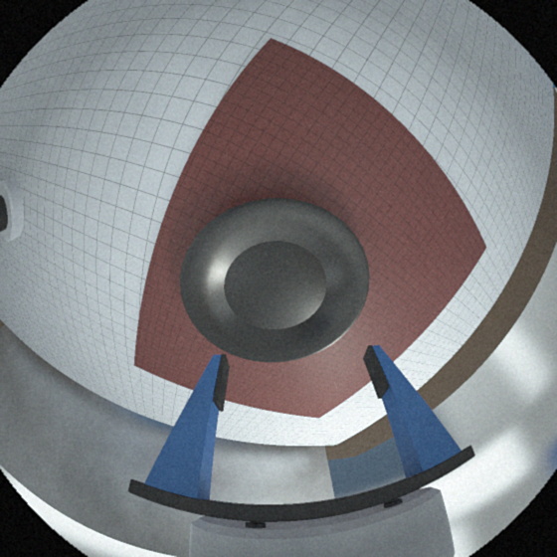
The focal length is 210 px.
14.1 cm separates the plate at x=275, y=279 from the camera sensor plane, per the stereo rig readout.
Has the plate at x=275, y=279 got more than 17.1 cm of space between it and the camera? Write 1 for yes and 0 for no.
0
